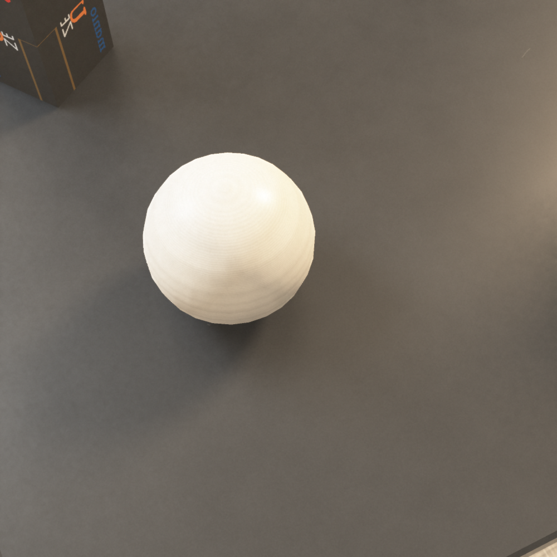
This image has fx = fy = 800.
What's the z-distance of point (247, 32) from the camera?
16.5 inches
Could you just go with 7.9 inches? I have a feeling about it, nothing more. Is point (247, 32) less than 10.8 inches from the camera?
no
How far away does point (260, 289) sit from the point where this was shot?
11.4 inches
